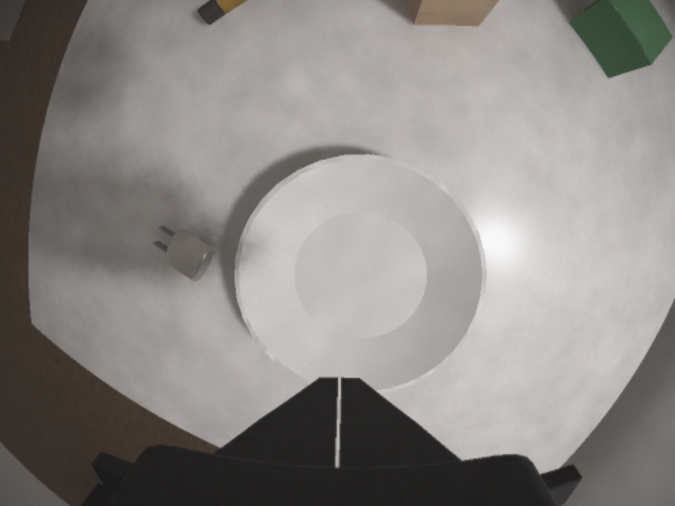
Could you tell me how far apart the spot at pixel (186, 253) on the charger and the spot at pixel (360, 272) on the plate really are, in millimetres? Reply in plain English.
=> 116 millimetres or so.
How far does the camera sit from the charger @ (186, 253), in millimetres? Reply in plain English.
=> About 196 millimetres.
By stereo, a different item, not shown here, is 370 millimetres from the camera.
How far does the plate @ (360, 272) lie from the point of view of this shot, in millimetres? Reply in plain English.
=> Close to 206 millimetres.
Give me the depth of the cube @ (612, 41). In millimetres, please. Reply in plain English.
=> 127 millimetres or so.
